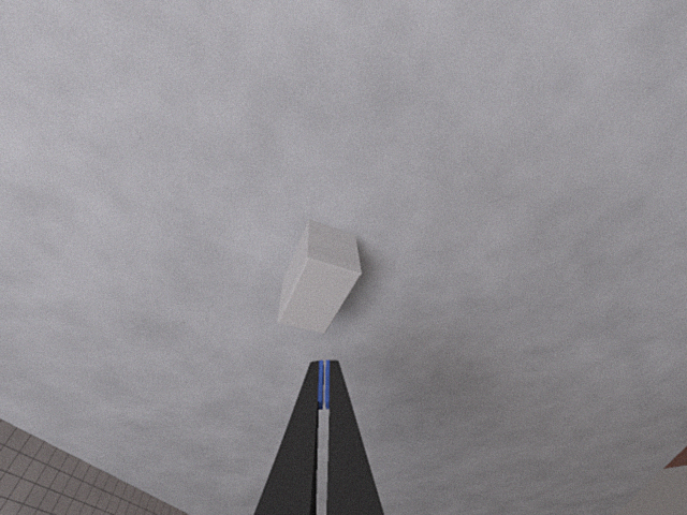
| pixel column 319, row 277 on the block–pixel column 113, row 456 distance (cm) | 40 |
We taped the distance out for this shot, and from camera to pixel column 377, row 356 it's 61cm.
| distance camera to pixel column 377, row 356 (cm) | 61 |
